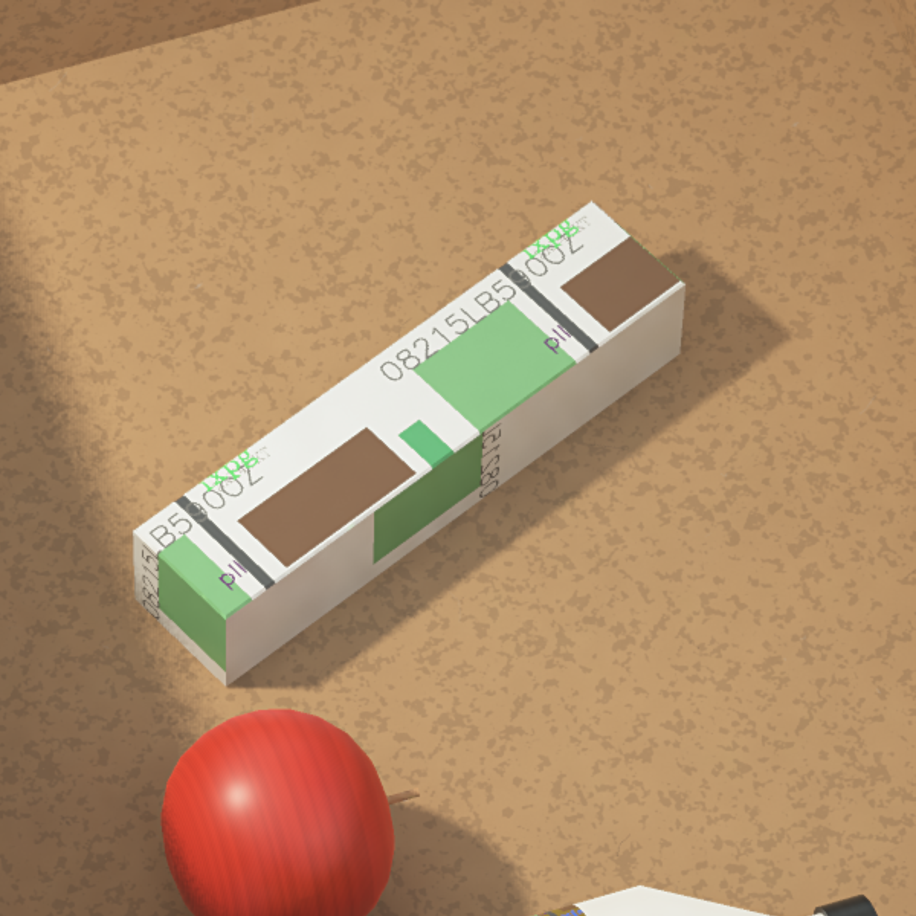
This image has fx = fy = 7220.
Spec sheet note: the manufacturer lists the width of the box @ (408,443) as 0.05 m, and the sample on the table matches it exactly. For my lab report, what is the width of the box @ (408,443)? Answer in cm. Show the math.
Real size = 5.0 cm (your figure)
So the width is 5.0 cm.
